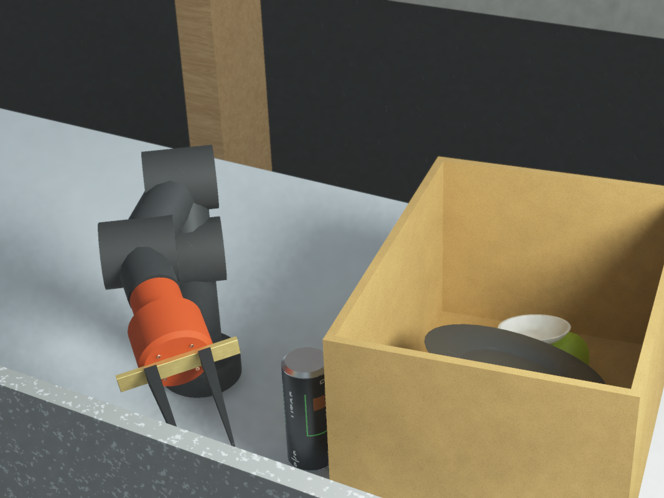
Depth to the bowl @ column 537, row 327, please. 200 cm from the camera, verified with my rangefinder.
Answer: The depth is 200 cm.
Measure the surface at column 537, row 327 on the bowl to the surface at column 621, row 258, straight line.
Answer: Straight line: 17 cm.
